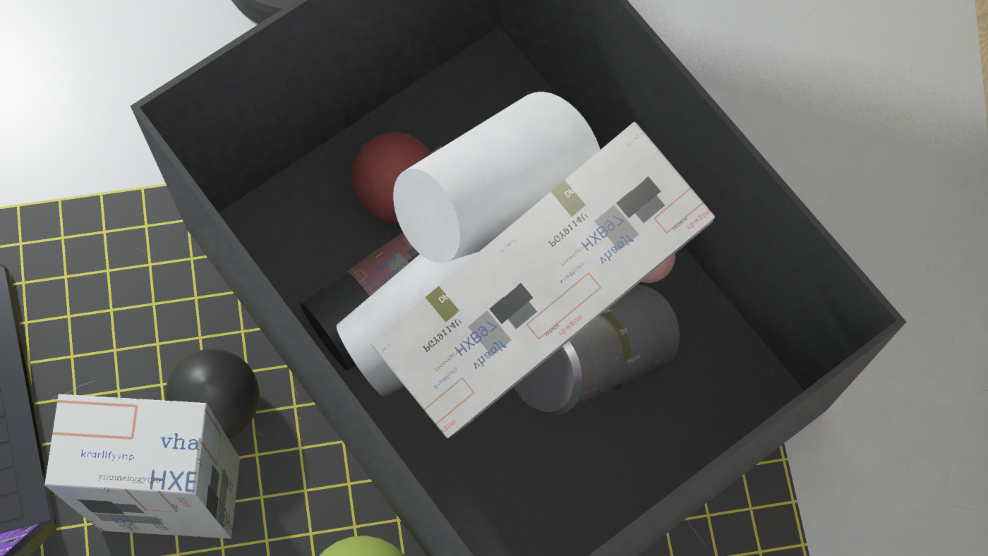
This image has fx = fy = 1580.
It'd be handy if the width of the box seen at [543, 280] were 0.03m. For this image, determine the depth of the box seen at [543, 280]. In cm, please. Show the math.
Actual size ≈ 7.4 cm
Edge pixels: (502, 233), (582, 329)
Size in the image = √((582 - 502)² + (329 - 233)²) = 125 px
Distance = focal length × actual size / size in the image = 1580 × 7.4 / 125 = 93.5 cm
